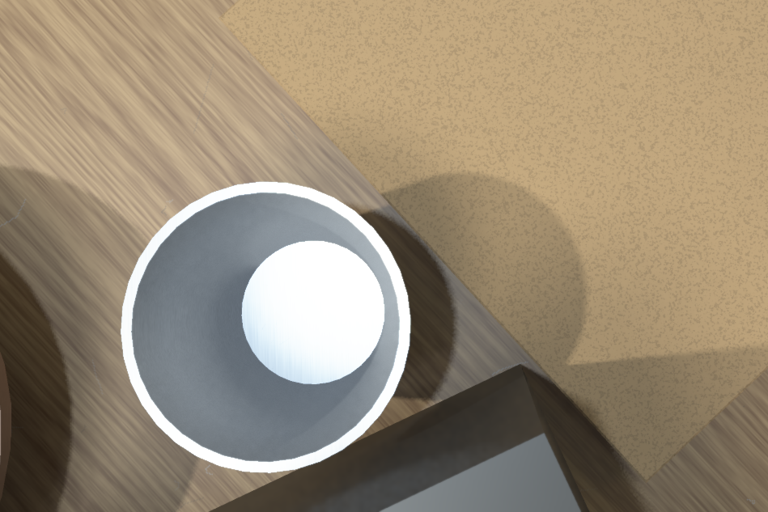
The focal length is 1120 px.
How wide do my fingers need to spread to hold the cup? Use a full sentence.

The width of the cup is 0.084 m.

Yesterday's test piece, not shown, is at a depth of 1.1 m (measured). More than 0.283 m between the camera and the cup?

Yes

